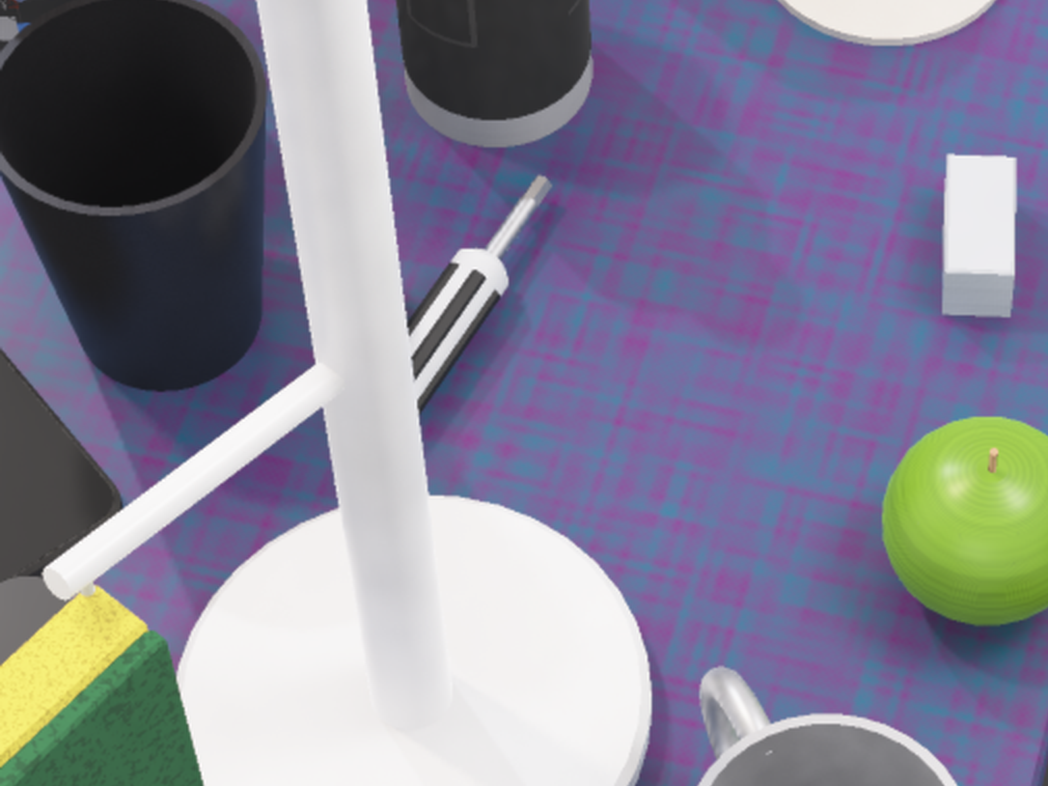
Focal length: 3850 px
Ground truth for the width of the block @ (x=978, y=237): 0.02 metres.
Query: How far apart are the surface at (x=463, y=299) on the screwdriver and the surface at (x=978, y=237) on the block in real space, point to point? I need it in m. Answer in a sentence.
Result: The direct distance between the surface at (x=463, y=299) on the screwdriver and the surface at (x=978, y=237) on the block works out to 0.15 metres.
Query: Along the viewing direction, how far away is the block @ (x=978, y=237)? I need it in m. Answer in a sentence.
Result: The distance between the lens and the block @ (x=978, y=237) is 1.12 metres.
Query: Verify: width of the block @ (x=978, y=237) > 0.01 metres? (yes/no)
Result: yes
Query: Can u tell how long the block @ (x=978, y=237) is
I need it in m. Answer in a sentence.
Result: The true length of the block @ (x=978, y=237), not its pixel size, is 0.05 metres.
